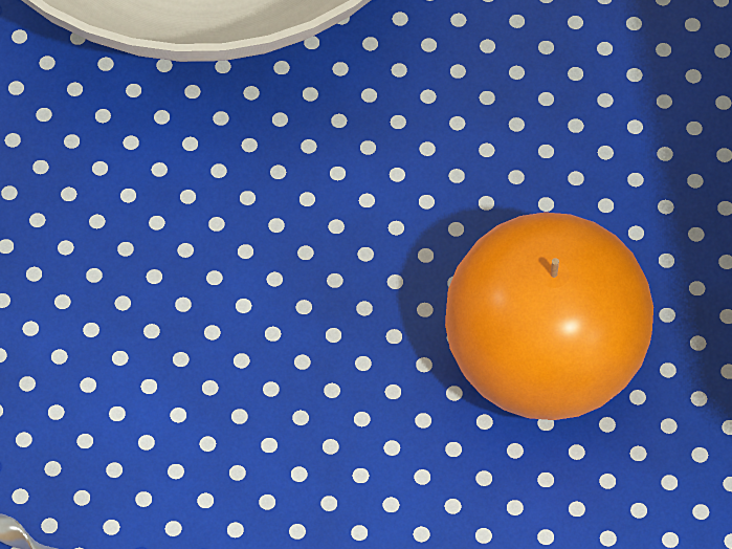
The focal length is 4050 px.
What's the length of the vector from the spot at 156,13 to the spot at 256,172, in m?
0.07
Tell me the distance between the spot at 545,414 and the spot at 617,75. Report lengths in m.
0.16
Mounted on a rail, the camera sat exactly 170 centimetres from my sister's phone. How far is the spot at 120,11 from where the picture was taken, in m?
1.51
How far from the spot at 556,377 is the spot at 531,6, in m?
0.18
